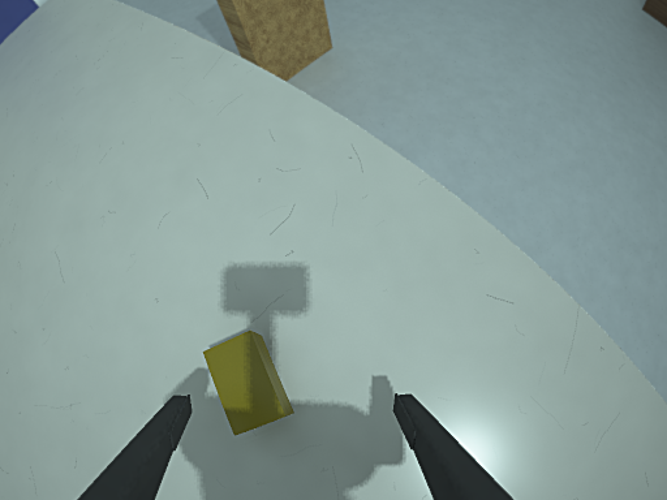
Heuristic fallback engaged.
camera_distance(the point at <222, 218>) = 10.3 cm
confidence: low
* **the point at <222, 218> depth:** 23.9 cm
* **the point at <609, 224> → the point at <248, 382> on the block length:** 145.4 cm
